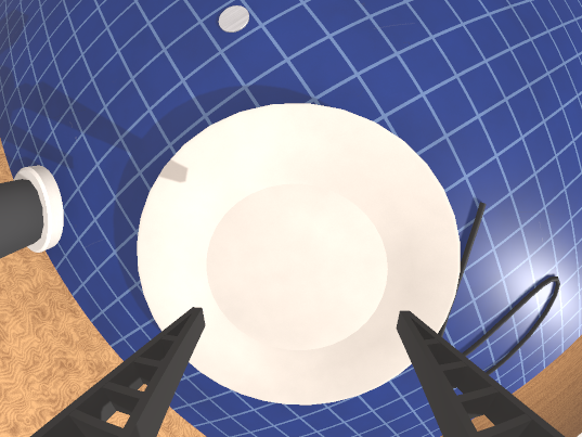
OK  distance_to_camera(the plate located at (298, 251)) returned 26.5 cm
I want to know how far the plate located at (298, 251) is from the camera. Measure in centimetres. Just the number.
26.5
